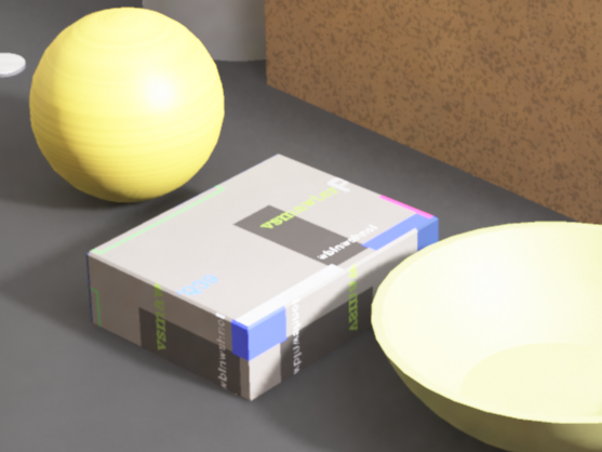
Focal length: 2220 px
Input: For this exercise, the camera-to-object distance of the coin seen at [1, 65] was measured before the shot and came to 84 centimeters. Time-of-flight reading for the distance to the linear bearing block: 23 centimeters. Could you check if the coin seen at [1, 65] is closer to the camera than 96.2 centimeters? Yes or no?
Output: yes
